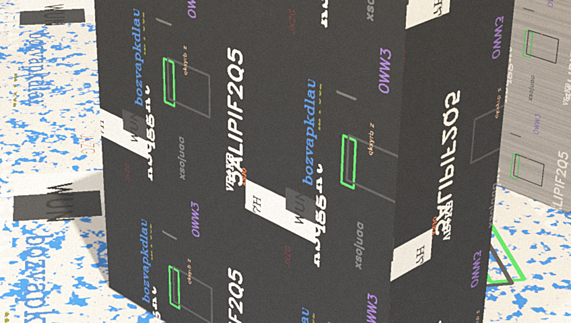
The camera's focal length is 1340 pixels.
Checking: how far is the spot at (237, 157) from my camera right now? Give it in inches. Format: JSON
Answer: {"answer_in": 21.2}
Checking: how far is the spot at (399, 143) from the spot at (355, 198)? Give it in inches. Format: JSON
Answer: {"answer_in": 1.4}
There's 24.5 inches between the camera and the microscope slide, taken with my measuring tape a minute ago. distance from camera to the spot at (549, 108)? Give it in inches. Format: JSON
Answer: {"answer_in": 27.5}
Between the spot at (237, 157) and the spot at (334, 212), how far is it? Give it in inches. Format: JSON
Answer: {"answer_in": 2.1}
